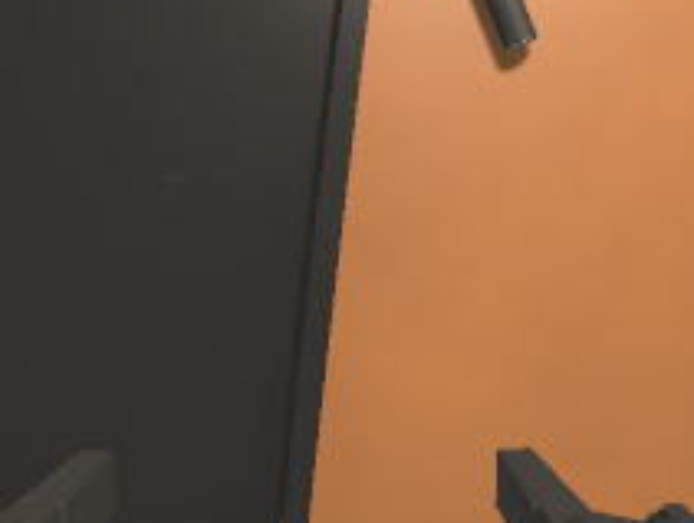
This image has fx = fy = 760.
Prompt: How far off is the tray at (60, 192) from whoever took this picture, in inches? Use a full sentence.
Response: The distance from the camera to the tray at (60, 192) is 8 inches.

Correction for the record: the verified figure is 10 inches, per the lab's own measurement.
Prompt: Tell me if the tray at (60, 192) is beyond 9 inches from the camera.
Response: Yes.

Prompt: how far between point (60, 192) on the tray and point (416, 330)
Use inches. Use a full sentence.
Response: The Euclidean distance from point (60, 192) on the tray to point (416, 330) measures 5 inches.

